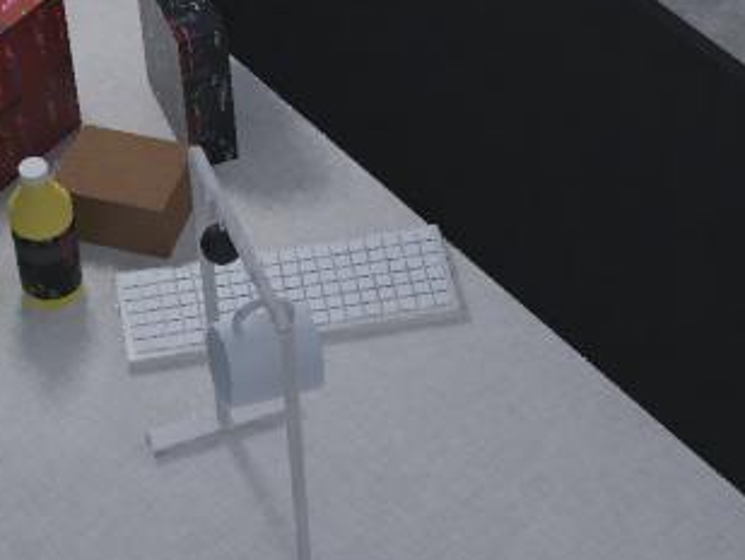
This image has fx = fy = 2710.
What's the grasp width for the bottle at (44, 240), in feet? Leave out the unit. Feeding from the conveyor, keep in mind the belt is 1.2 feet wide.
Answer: 0.2
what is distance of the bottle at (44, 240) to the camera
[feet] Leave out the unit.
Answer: 9.3
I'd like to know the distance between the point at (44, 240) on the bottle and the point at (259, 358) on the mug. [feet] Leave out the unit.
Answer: 1.6
